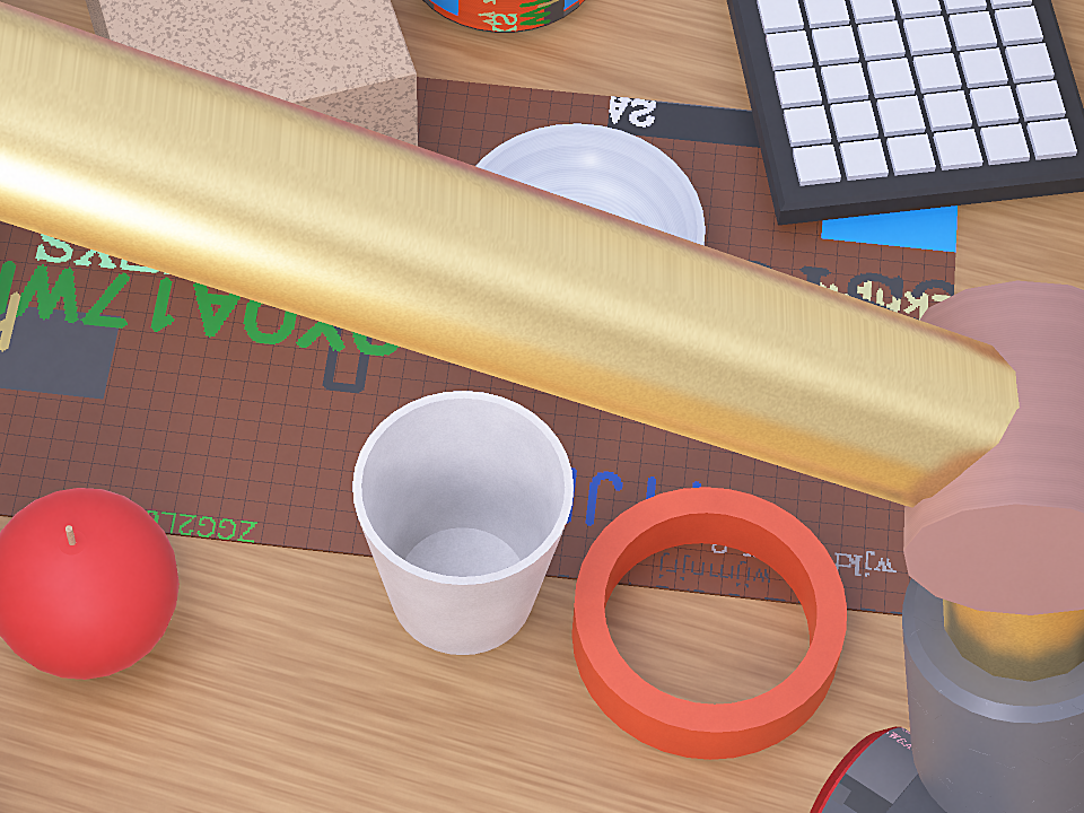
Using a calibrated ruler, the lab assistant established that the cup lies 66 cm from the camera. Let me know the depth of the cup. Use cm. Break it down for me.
Distance = 66.0 cm (your figure)
There's nothing to calculate: the depth is 66.0 cm.
